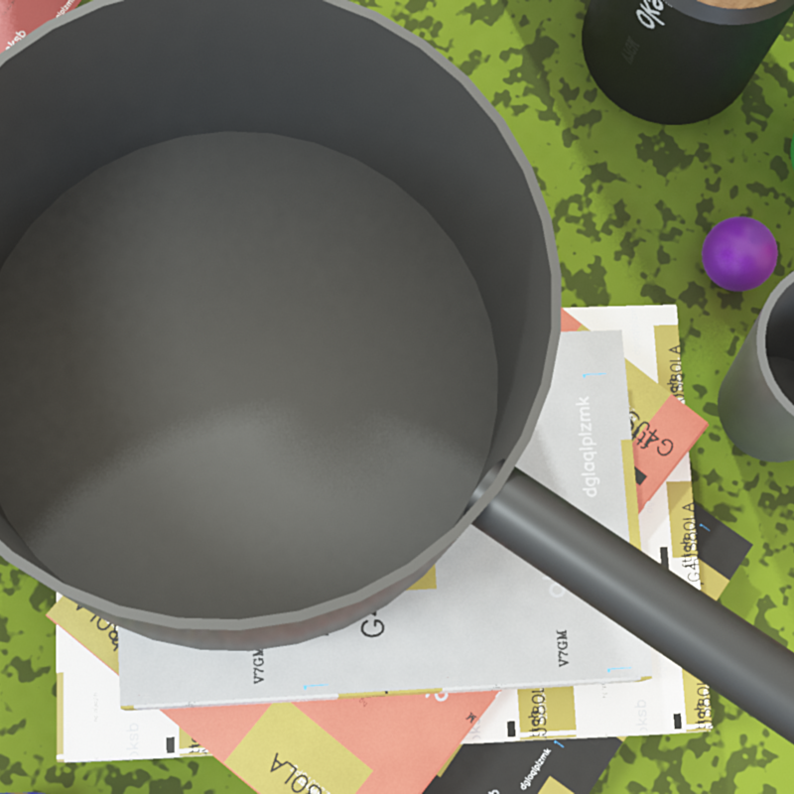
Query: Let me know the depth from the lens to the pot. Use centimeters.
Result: ~60.7 centimetres
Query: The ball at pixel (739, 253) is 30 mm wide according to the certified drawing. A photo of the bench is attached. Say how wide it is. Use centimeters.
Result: 3 centimetres
